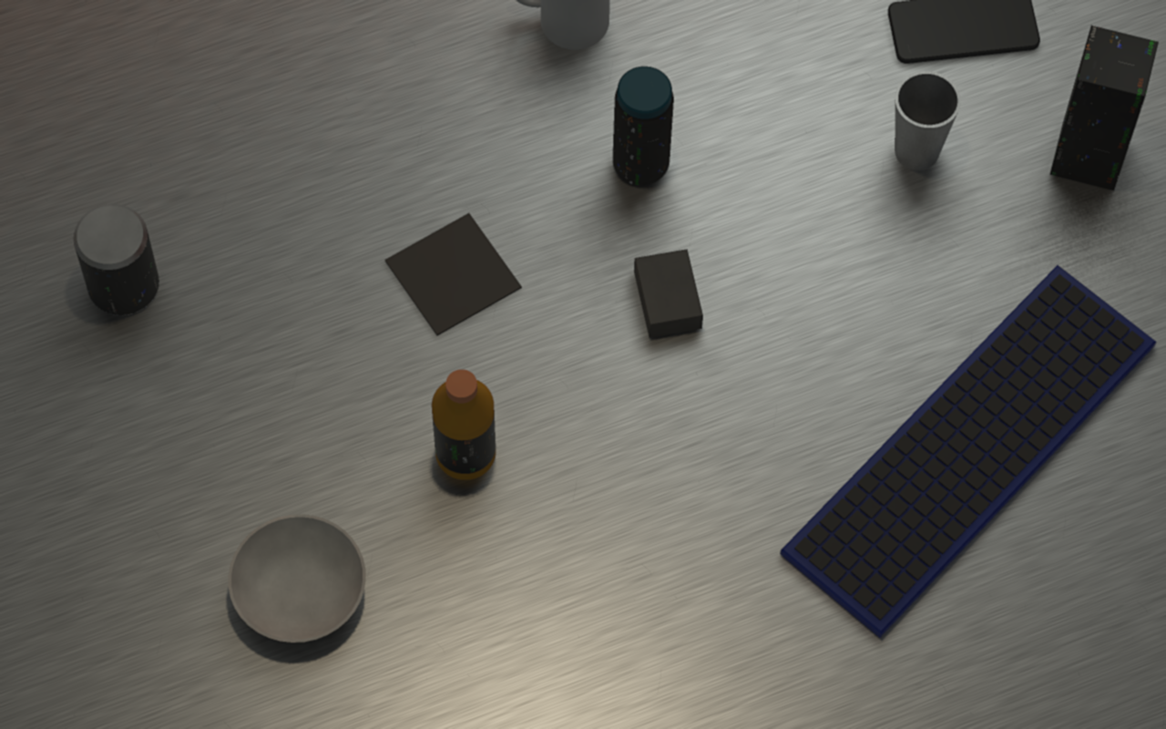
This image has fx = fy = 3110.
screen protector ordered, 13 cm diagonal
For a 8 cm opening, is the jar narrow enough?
Yep
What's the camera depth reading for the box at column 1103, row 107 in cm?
312 cm
